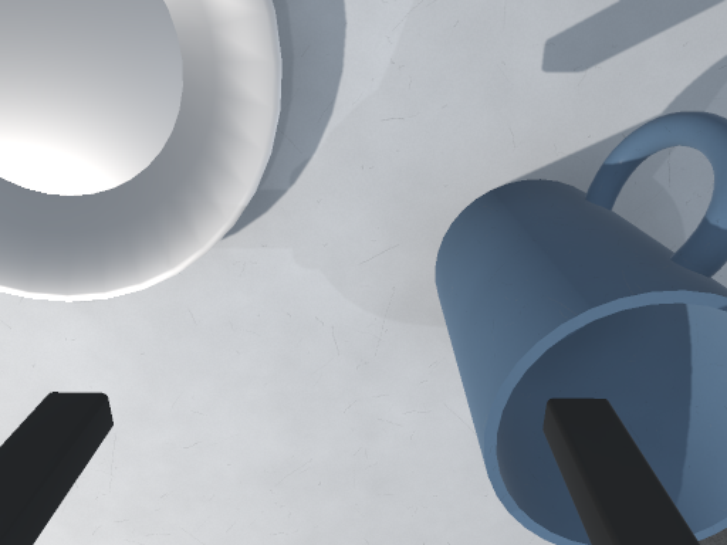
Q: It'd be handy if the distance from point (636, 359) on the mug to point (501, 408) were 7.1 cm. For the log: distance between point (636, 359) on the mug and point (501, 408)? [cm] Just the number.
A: 9.7
